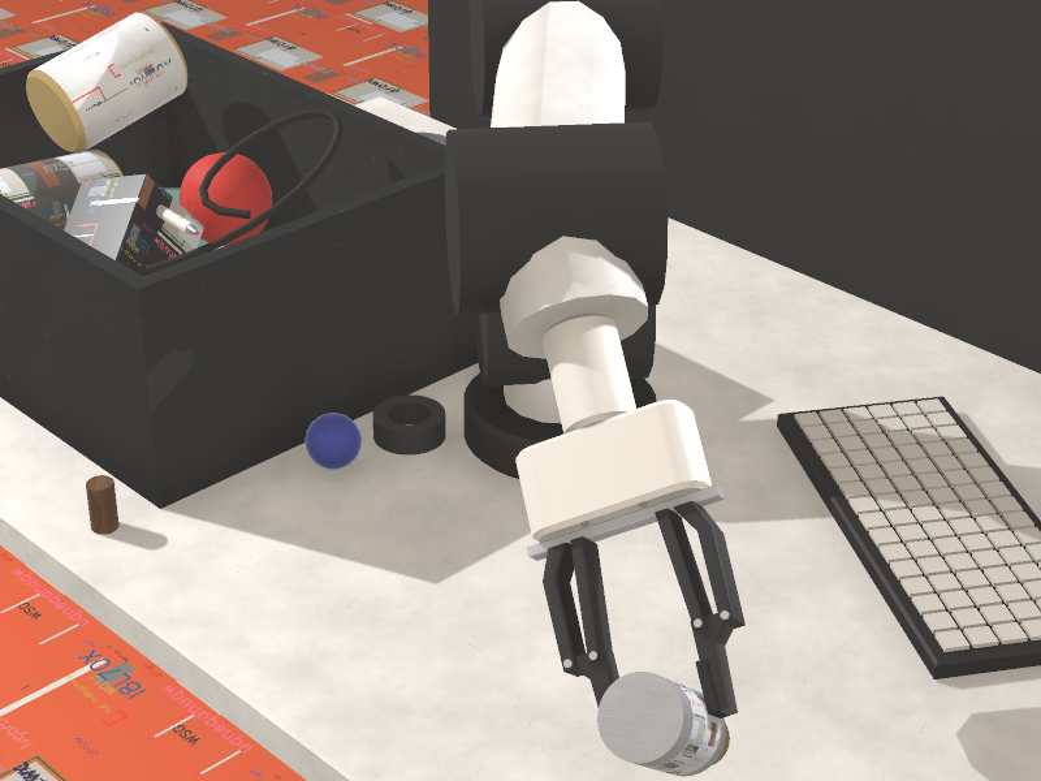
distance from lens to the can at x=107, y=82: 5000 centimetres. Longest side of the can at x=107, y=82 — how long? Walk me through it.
5000 centimetres can't be right, so I'll go by the picture.
Distance from the camera ≈ 158.9 cm
Endpoints: (39, 122), (174, 42)
Span in the image = √((174 - 39)² + (122 - 42)²) = 157 px
Focal length ≈ 1990 px
Real span = distance from the camera · span in the image / focal length = 158.9 · 157 / 1990 = 12.5 cm
